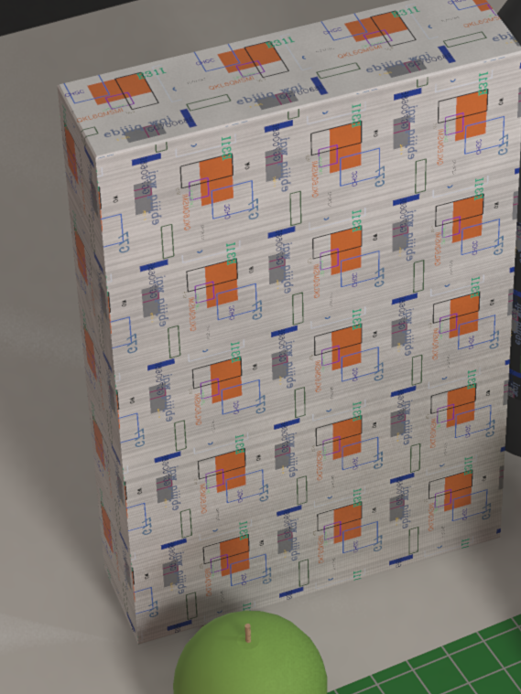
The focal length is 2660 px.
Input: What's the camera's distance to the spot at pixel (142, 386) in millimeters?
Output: 1170 millimeters
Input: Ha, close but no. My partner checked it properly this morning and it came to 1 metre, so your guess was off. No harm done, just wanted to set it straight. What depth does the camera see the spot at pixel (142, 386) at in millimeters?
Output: 1000 millimeters
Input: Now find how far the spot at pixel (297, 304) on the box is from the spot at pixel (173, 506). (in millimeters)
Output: 104 millimeters
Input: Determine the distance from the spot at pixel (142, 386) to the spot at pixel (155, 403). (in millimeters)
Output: 12 millimeters
